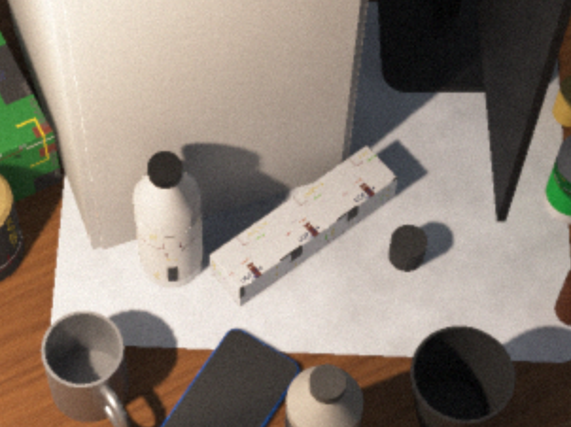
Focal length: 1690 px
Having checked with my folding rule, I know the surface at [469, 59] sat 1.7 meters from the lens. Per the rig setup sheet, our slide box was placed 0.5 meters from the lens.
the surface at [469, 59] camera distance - 1.7 meters
